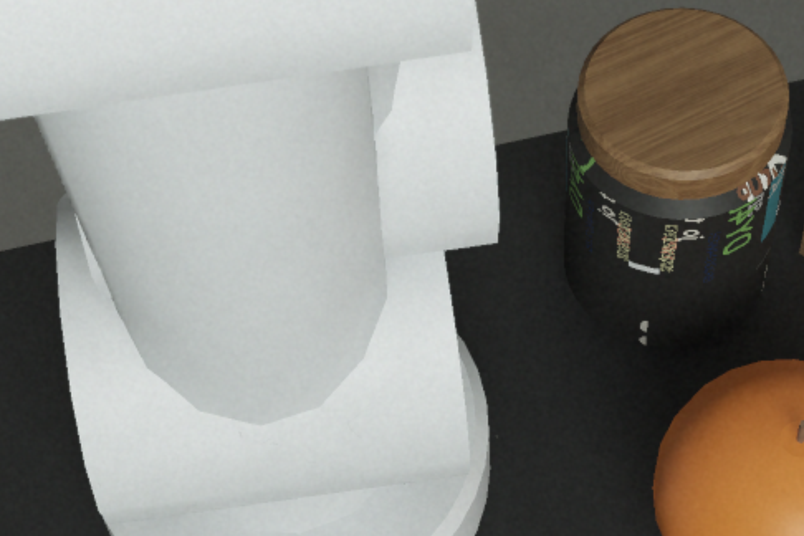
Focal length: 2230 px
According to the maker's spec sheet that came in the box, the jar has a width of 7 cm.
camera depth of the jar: 70 cm.
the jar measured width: 7 cm.
